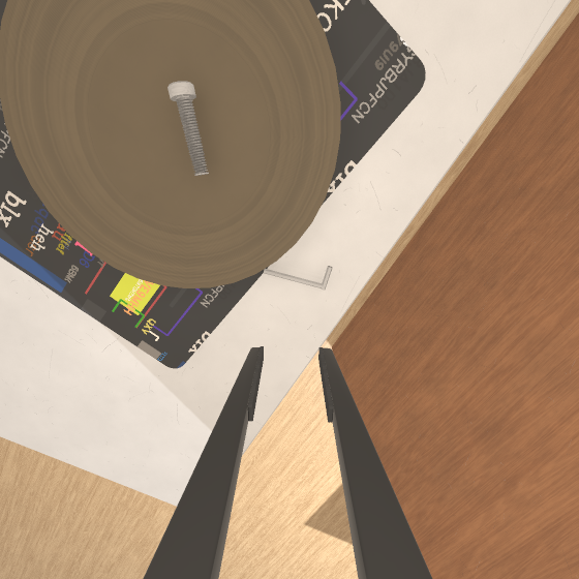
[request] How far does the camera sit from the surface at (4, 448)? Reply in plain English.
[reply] Close to 53.8 in.
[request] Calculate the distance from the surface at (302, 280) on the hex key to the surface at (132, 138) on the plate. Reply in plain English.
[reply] Around 7.2 in.
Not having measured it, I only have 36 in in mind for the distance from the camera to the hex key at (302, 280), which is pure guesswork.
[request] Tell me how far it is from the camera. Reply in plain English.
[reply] Somewhere near 10.9 in.
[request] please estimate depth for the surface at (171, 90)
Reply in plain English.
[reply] About 8.3 in.
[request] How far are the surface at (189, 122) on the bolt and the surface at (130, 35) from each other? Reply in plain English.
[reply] ~2.8 in
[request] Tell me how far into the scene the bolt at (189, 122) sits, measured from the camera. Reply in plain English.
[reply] Its depth is about 8.7 in.
